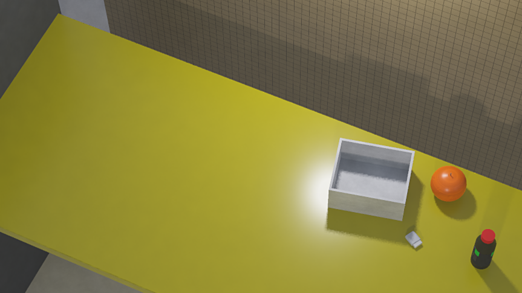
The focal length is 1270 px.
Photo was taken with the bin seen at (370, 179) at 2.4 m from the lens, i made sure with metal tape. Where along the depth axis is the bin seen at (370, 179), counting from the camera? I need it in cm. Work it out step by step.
Depth = 240.0 cm (given)
There's nothing to calculate: the depth is 240.0 cm.
